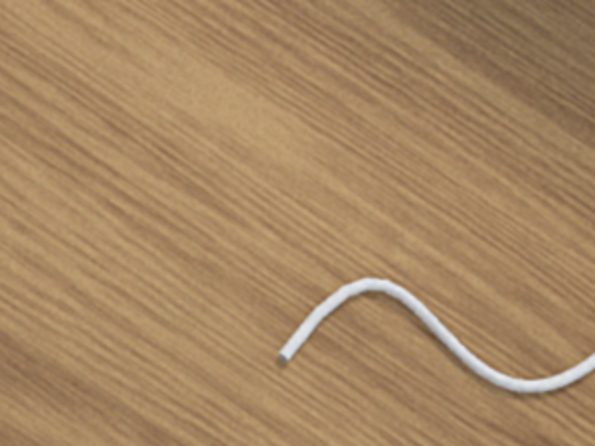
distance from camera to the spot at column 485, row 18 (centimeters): 44.6
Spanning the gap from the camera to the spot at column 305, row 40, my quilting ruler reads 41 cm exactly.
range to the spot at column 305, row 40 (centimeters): 41
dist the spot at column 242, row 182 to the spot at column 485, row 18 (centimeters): 18.3
